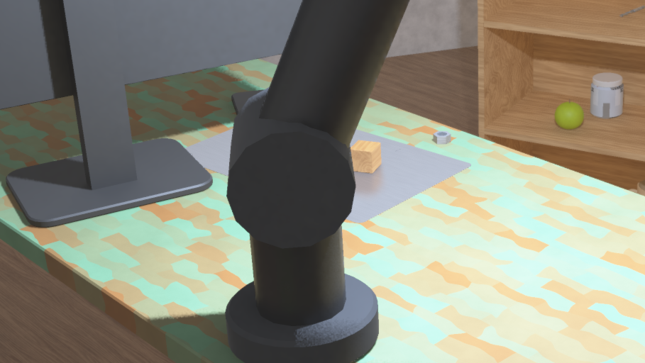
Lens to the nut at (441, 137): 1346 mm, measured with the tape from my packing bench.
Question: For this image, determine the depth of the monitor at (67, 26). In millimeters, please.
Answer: Approx. 1200 mm

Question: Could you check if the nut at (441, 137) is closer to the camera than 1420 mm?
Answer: Yes

